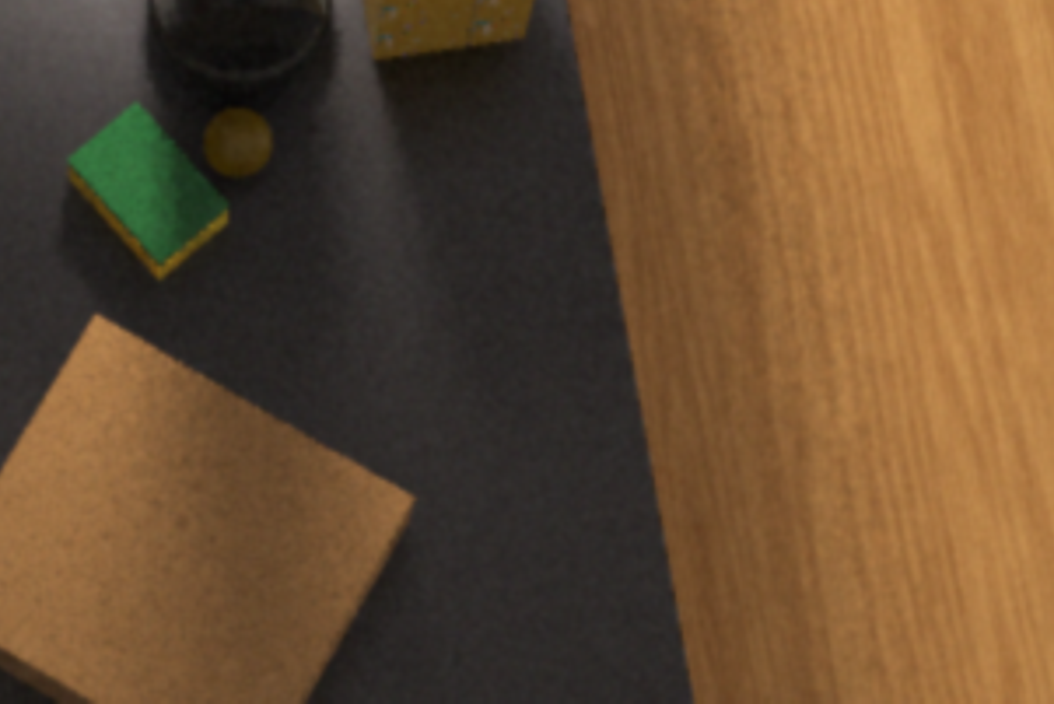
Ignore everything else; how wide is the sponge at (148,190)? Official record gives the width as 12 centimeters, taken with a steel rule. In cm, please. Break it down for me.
Physical span = 12.0 cm (from the question)
Answer: 12.0 cm
